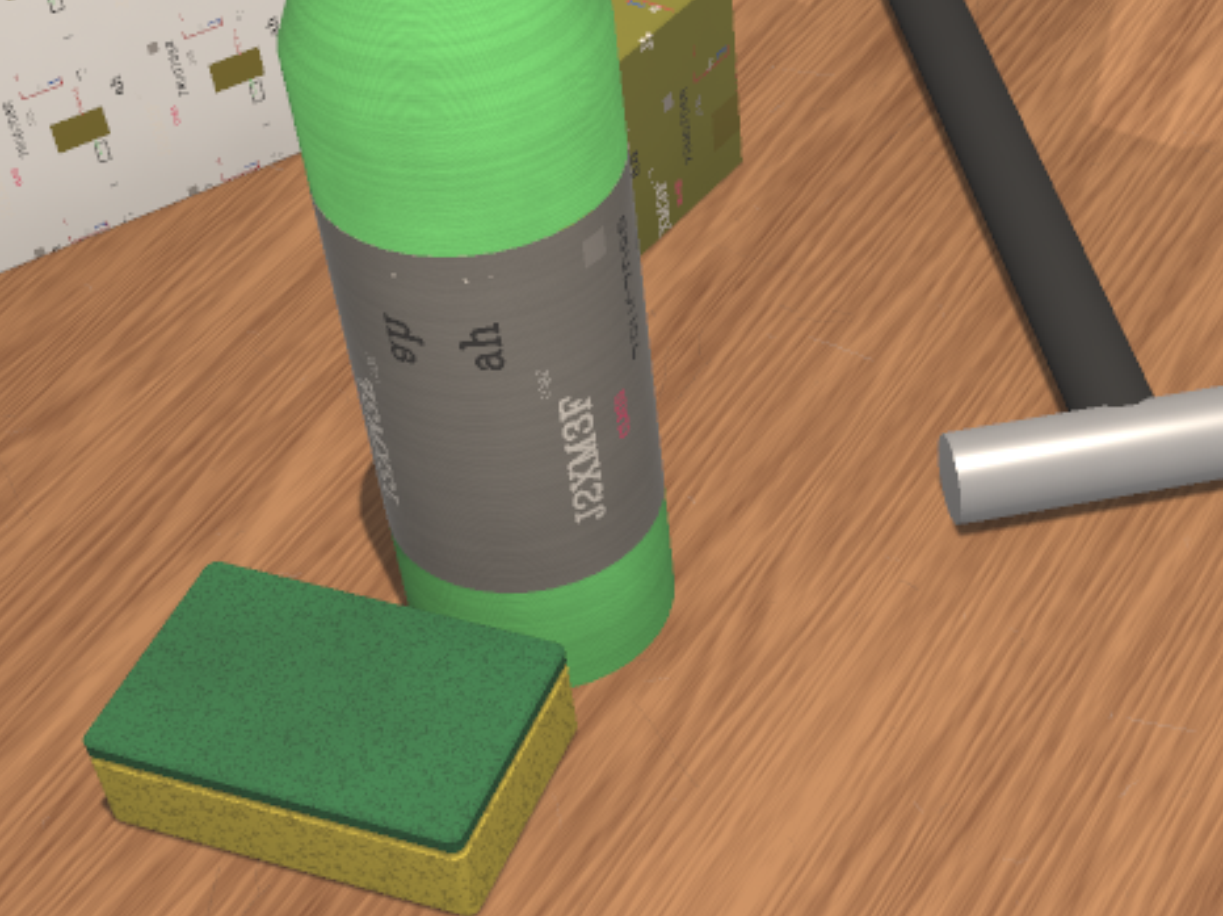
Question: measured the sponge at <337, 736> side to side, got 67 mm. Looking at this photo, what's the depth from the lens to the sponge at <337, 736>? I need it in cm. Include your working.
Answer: Physical span = 6.7 cm (given)
Opposite edges: (293, 868), (367, 599)
Apparent span = sqrt((367 - 293)^2 + (868 - 599)^2) = 279 px
Focal length: about 2260 px
Depth = focal length * physical span / apparent span = 2260 * 6.7 / 279 = 54.3 cm
